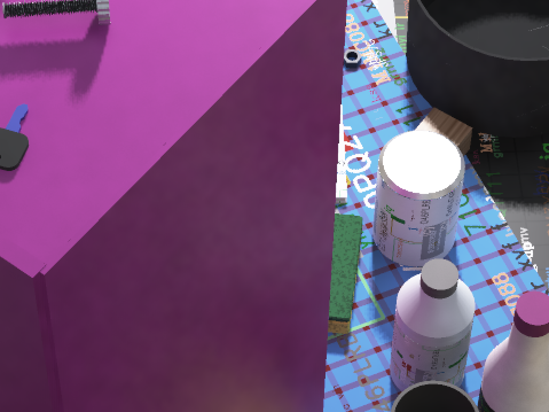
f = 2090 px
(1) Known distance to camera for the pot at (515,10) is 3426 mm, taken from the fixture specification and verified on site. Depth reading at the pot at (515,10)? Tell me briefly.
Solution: Seen from the camera, the pot at (515,10) lies at a depth of 3426 mm.
